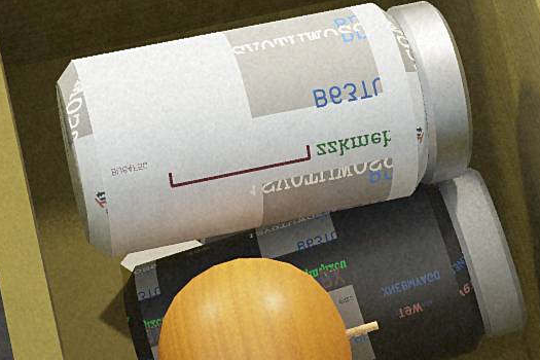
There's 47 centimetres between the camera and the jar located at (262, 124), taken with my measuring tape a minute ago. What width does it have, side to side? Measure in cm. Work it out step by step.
Depth ≈ 47.0 cm (your figure)
Opposite edges: (248, 27), (286, 220)
Size in pixels = √((286 - 248)² + (220 - 27)²) = 197 px
Focal length ≈ 1960 px
Real size = depth × size in pixels / focal length = 47.0 × 197 / 1960 = 4.7 cm
